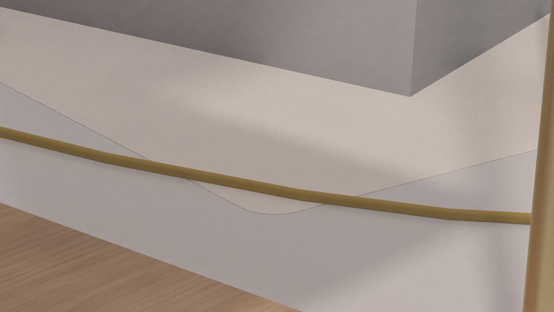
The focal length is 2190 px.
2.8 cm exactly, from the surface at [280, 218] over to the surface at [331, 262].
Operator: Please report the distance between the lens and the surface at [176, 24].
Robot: 63.9 cm
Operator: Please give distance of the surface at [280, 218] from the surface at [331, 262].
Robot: 2.8 cm
